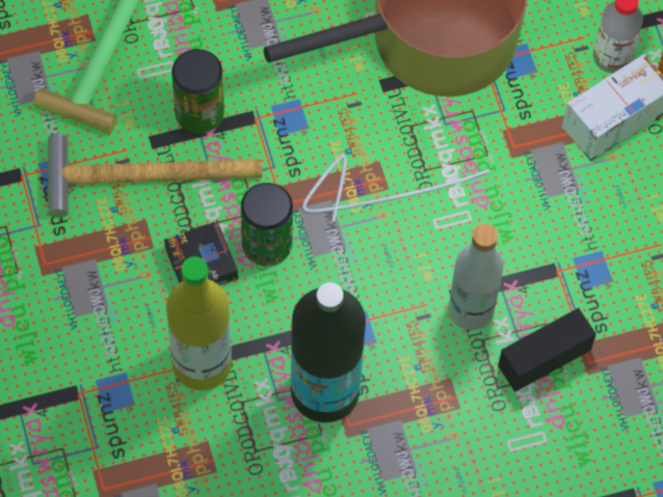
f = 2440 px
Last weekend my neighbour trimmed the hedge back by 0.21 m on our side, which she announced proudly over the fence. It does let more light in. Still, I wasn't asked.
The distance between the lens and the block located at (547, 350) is 3.07 m.
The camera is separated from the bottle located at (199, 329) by 2.92 m.
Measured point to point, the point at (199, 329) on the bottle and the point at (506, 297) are 0.45 m apart.
